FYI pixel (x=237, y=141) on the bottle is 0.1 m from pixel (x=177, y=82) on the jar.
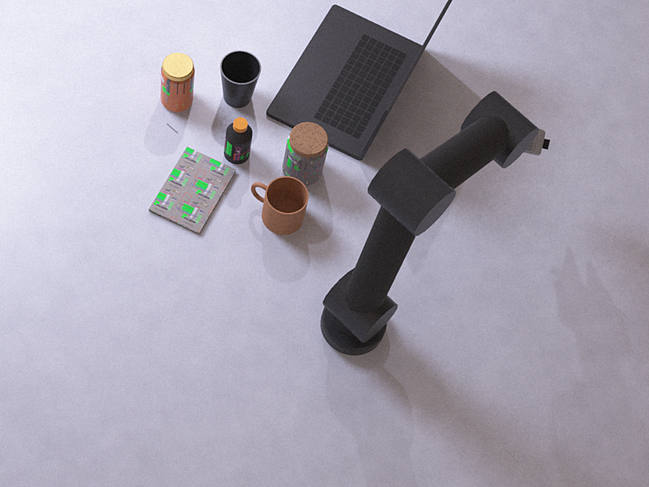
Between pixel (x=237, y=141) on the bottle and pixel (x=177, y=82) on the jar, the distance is 0.1 m.
